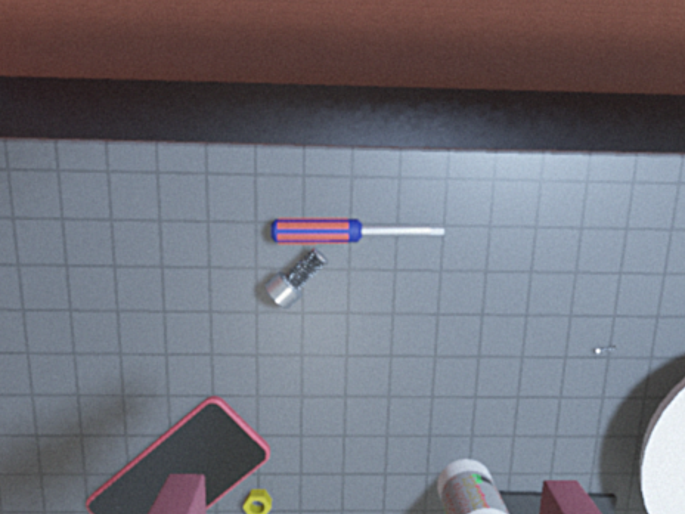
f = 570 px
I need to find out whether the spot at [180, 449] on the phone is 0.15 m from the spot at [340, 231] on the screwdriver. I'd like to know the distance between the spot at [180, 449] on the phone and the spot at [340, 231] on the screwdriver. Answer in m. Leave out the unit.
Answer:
0.212
